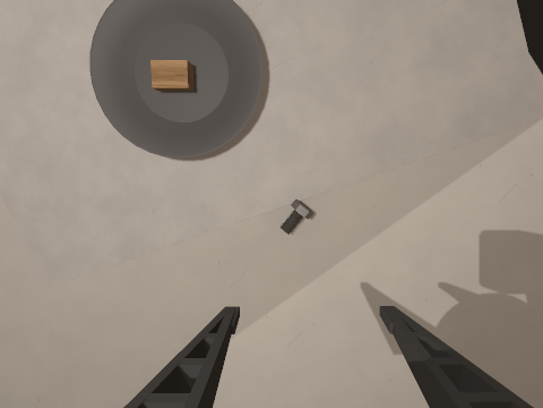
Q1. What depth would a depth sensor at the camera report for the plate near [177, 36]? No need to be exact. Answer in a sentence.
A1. Its depth is about 40 centimeters.

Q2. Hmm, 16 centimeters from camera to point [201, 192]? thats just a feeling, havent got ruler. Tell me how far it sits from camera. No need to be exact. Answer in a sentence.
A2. It's 44 centimeters away.

